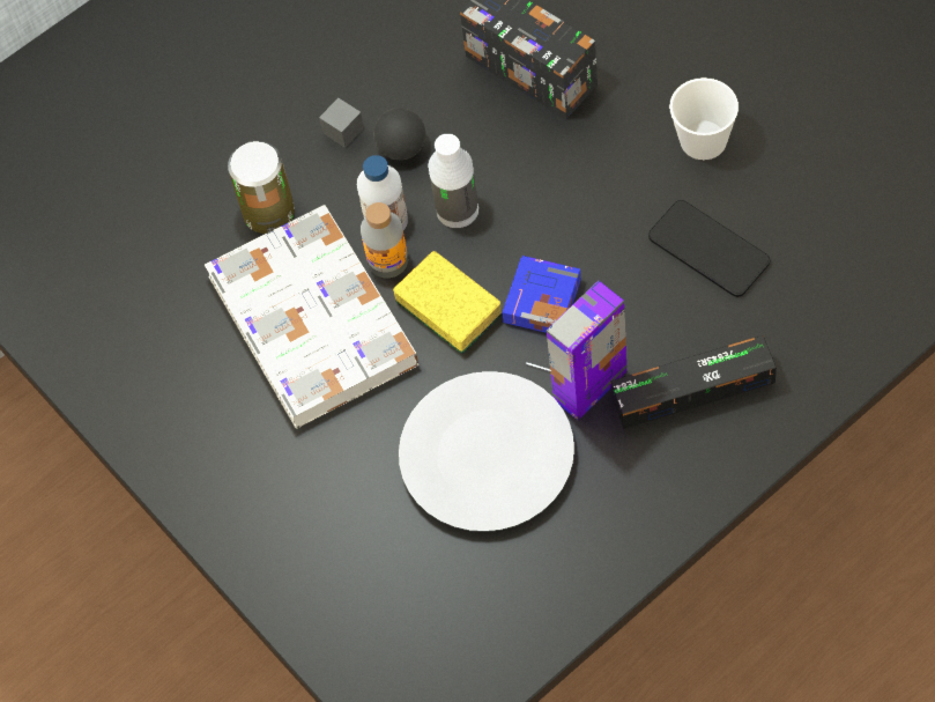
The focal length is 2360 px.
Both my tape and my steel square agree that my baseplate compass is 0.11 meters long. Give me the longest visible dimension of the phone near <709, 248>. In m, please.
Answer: About 0.14 meters.
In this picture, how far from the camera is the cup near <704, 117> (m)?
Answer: About 3.03 meters.
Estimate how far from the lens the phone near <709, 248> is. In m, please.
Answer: About 2.94 meters.
